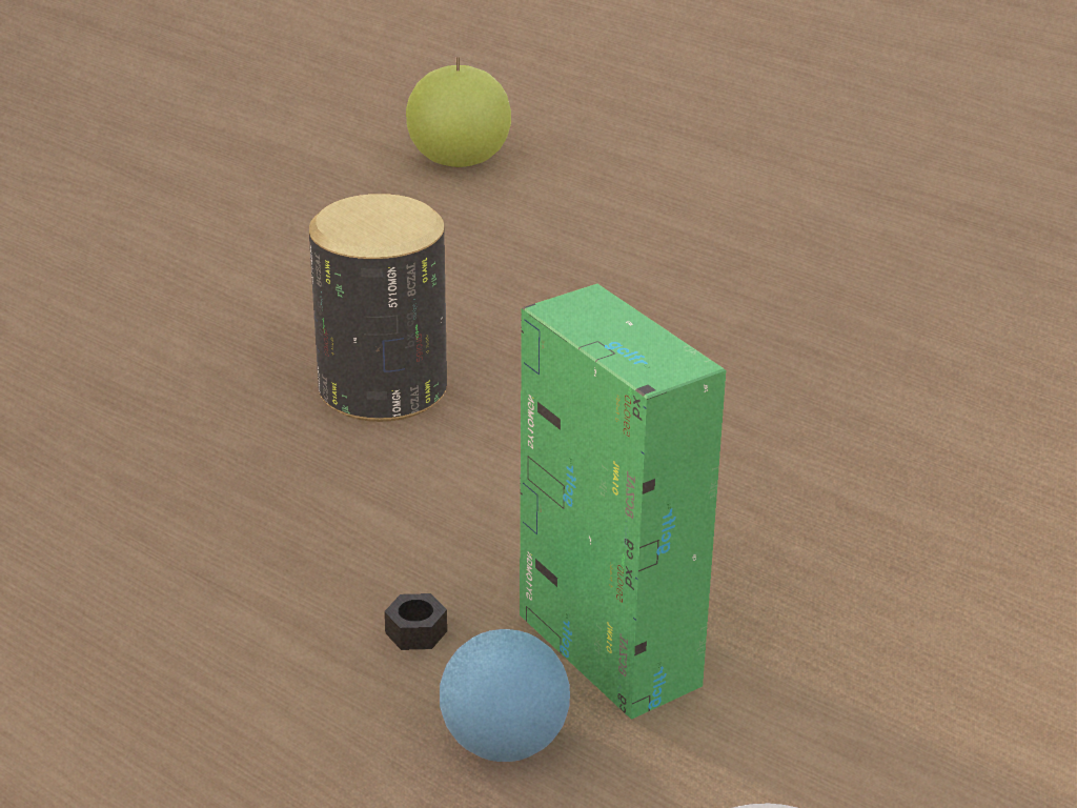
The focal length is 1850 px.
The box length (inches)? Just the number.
7.3
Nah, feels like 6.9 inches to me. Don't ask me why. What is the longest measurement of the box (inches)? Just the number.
7.3
